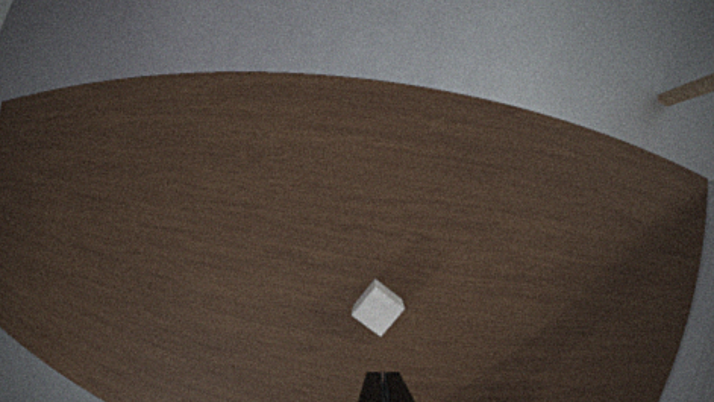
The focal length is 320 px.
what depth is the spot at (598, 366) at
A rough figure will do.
40 centimetres
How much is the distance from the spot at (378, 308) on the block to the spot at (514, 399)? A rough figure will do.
30 centimetres
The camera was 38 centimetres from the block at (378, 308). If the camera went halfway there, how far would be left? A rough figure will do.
19 centimetres
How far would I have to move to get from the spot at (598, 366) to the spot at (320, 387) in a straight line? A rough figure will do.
48 centimetres
